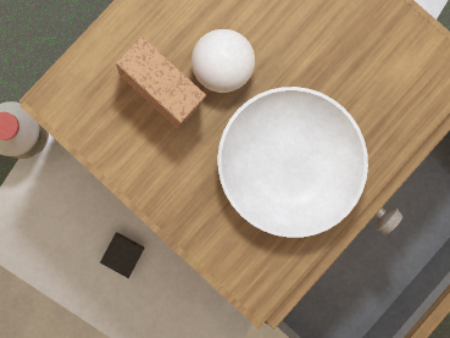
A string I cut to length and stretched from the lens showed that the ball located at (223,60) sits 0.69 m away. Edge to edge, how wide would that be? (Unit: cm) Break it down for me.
Depth ≈ 69.0 cm (as stated)
Edge pixels: (192, 61), (254, 61)
Apparent size = 254 - 192 = 62 px
Focal length ≈ 830 px
True size = depth × apparent size / focal length = 69.0 × 62 / 830 = 5.2 cm
